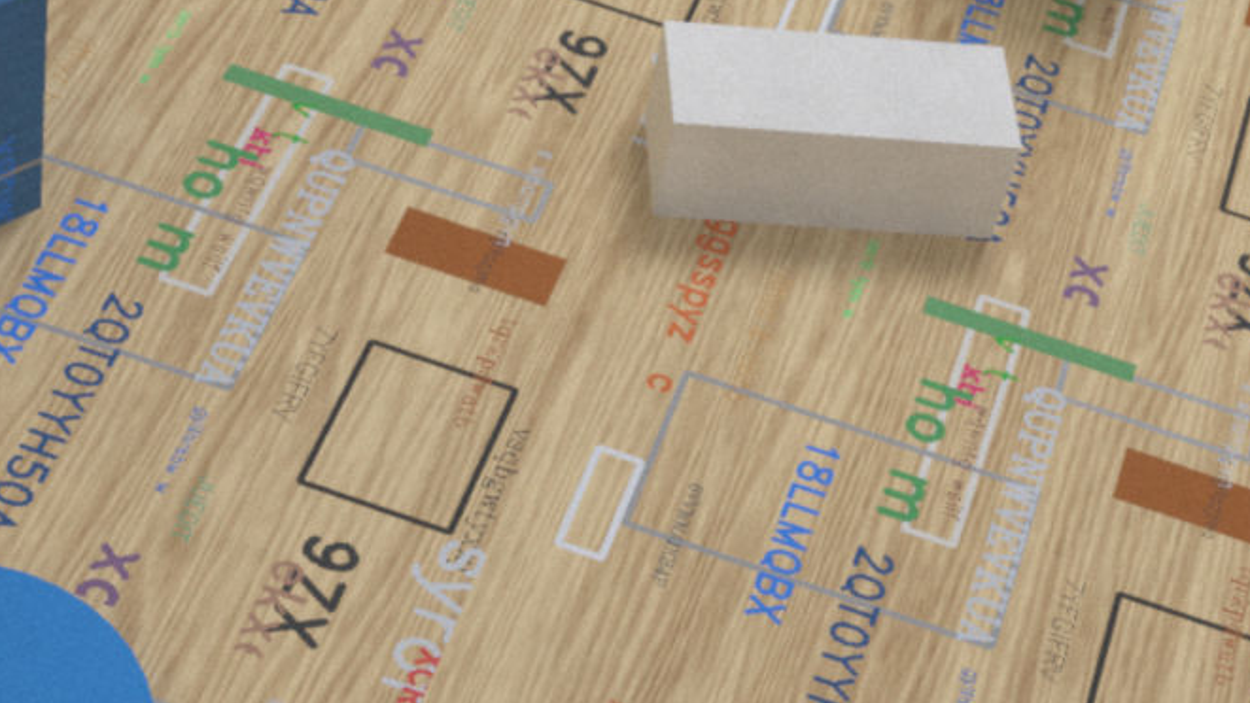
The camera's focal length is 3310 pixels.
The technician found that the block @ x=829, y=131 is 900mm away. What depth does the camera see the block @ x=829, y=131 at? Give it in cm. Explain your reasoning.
Distance from the camera ≈ 90.0 cm, as given
So the depth is 90.0 cm.
